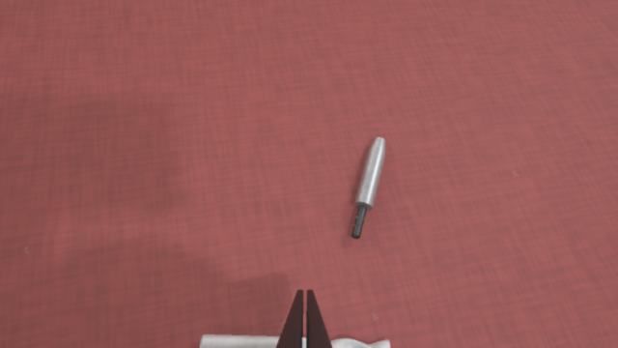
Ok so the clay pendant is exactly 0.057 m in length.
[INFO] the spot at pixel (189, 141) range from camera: 0.183 m
